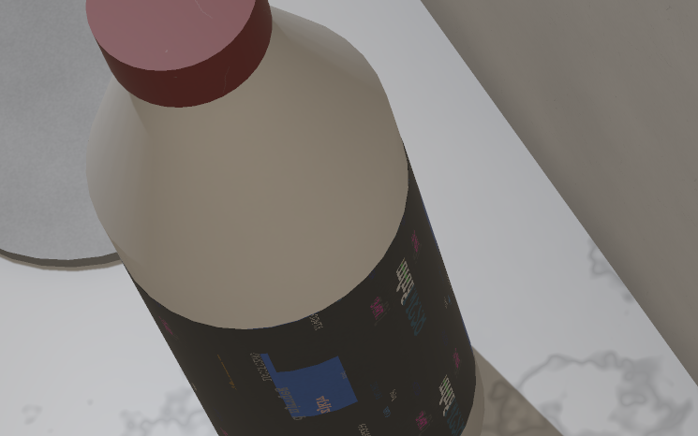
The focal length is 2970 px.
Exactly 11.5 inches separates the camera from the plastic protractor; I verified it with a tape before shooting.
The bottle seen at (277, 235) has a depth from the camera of 21.1 inches.
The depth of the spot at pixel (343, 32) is 28 inches.
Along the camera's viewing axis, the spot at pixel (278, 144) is 20.7 inches out.
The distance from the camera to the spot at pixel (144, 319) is 27 inches.
